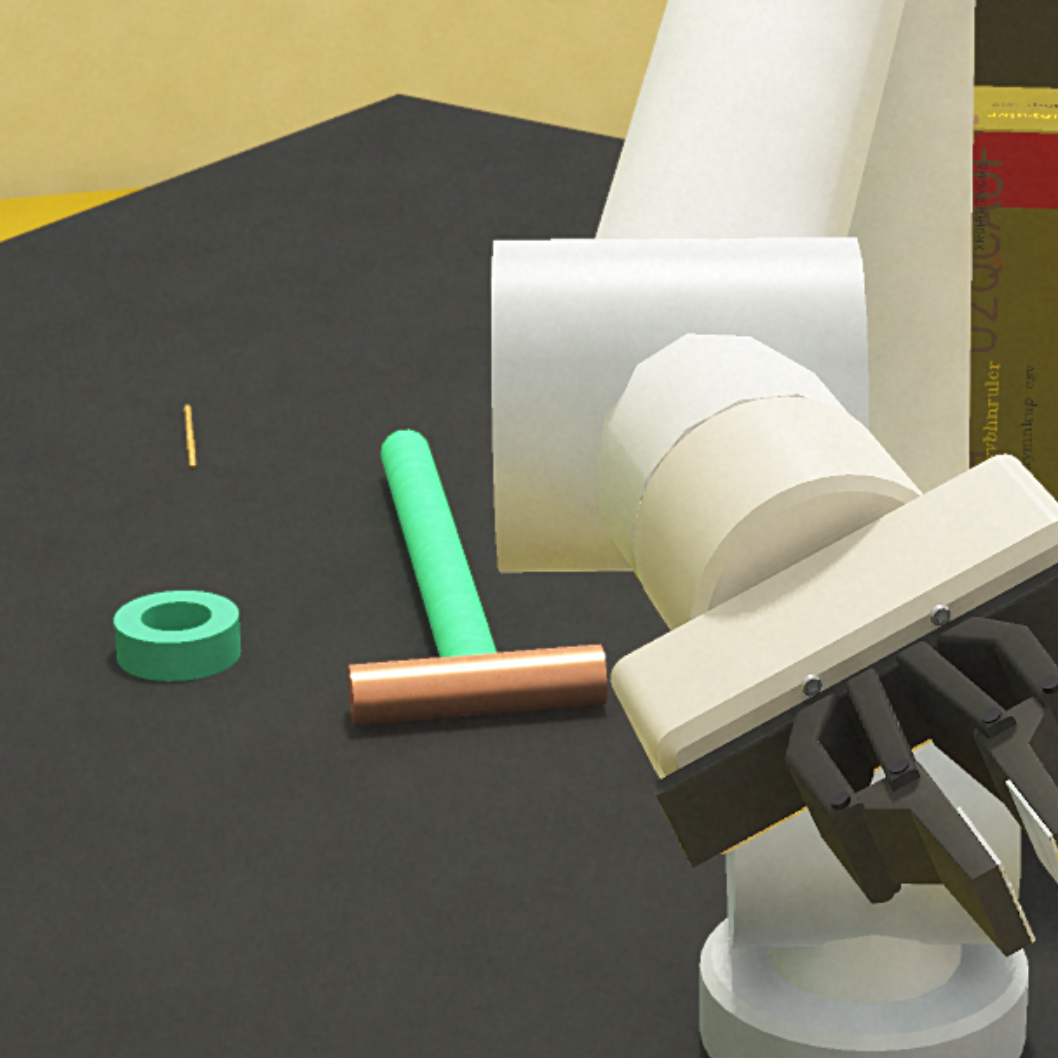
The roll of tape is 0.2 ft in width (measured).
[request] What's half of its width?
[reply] It works out to 0.1 ft.
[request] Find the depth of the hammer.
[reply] It's 5.5 ft away.
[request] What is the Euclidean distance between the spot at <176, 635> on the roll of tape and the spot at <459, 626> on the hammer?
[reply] Straight line: 0.5 ft.
